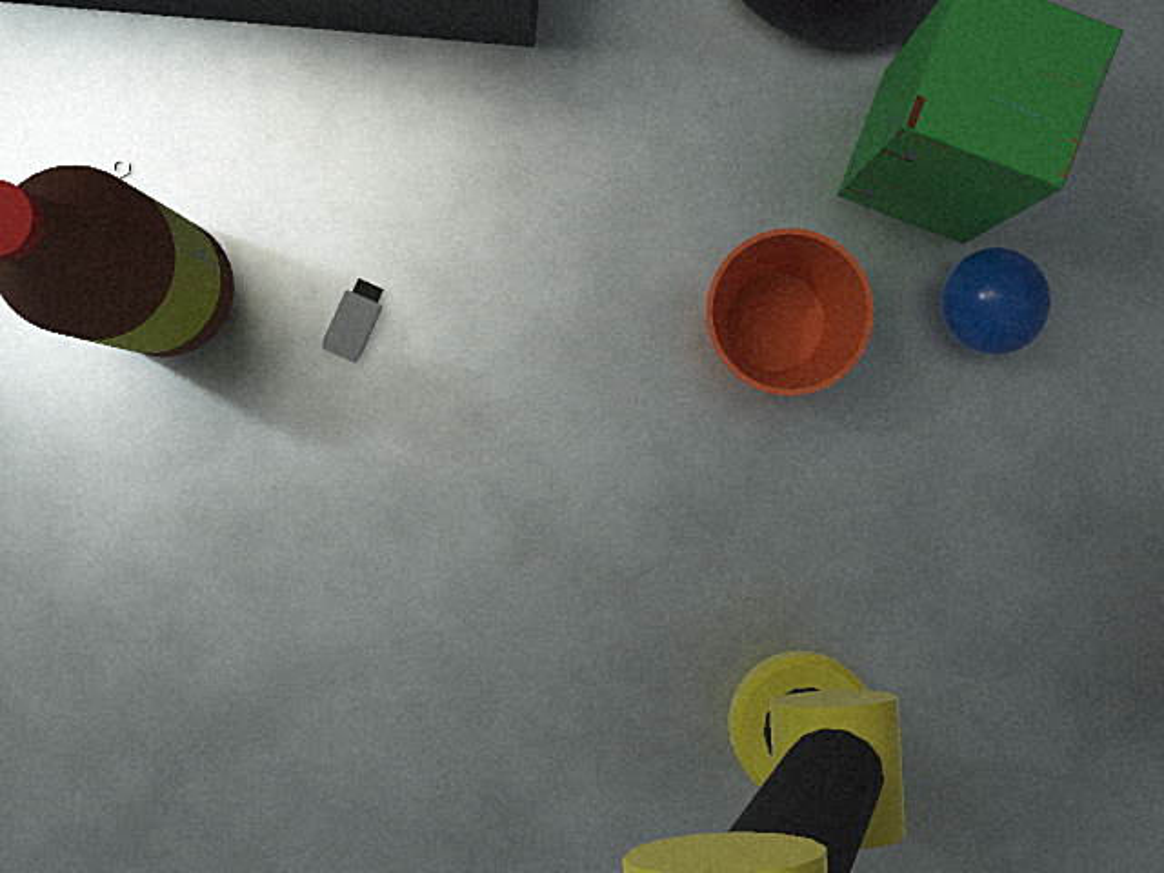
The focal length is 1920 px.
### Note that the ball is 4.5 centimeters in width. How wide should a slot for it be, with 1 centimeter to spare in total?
That comes to 5.5 centimeters.

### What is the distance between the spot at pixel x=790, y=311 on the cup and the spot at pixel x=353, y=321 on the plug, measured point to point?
I get 19 centimeters.

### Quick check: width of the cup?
6.7 centimeters

